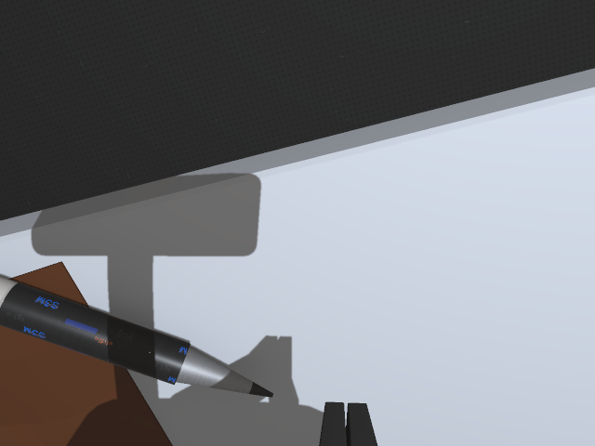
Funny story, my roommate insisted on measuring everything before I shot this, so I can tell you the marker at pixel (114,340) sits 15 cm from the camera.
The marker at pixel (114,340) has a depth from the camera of 15 cm.
